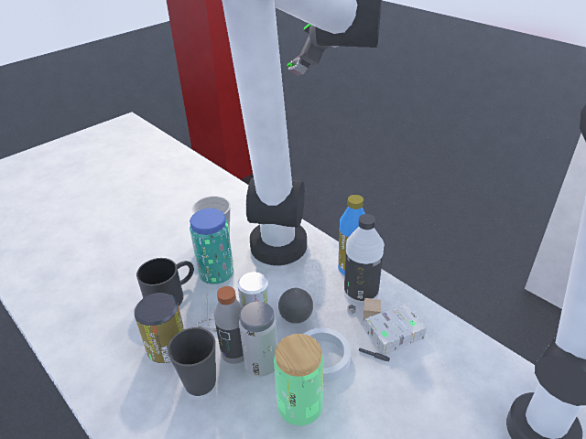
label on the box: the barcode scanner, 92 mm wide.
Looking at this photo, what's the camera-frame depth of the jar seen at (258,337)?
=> 801 mm
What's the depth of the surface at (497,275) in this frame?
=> 2278 mm
